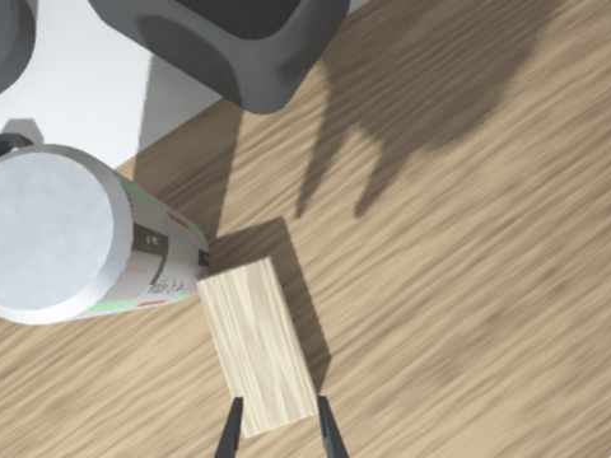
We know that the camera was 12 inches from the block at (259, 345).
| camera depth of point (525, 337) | 13.9 inches |
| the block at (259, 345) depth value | 12 inches |
